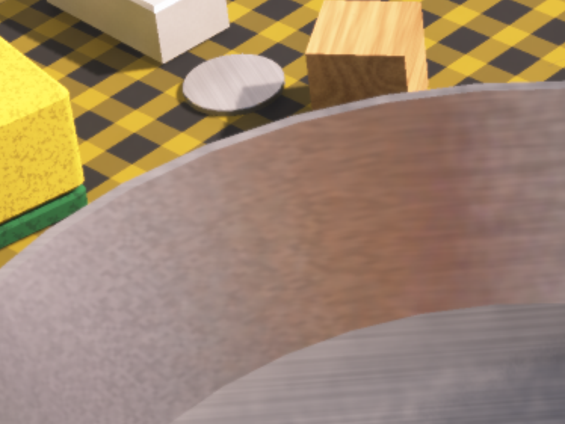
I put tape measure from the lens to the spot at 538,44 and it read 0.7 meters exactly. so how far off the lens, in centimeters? 70
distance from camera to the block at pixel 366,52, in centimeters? 66
